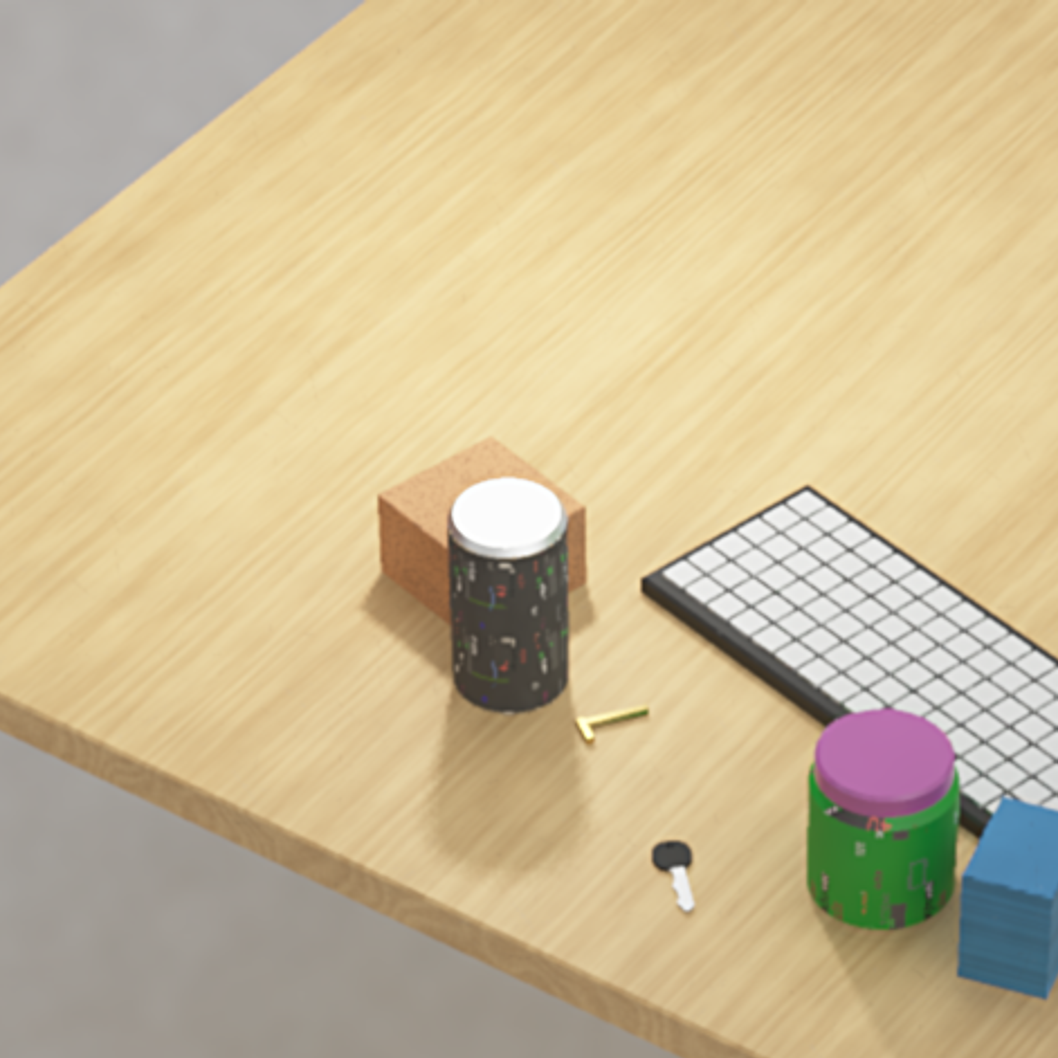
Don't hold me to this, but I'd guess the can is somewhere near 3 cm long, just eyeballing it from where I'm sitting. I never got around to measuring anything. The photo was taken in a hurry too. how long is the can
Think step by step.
Depth ≈ 312.4 cm
Endpoints: (506, 481), (510, 712)
Apparent size = √((510 - 506)² + (712 - 481)²) = 231 px
Focal length ≈ 5640 px
Physical size = depth × apparent size / focal length = 312.4 × 231 / 5640 = 12.8 cm
